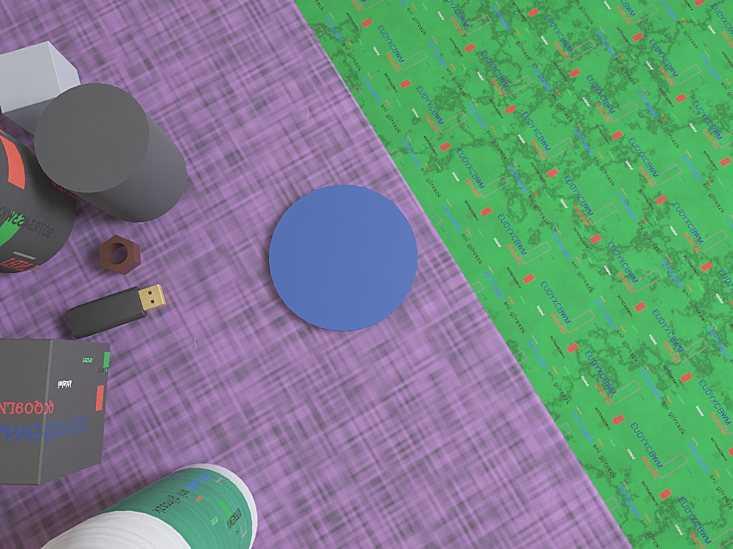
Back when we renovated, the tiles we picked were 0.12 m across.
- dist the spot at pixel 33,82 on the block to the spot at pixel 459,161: 0.99 m
